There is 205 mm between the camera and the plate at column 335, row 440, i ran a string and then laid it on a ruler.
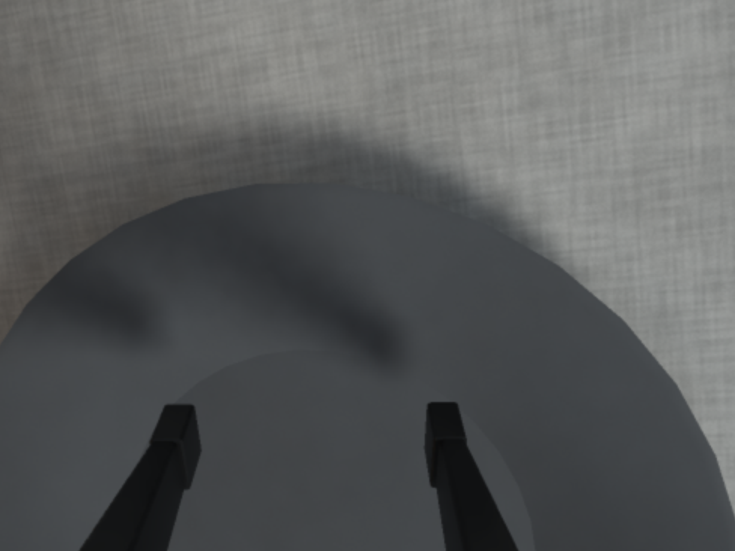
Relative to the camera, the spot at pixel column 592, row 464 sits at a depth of 183 mm.
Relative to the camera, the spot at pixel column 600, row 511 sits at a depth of 186 mm.
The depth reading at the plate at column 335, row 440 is 205 mm.
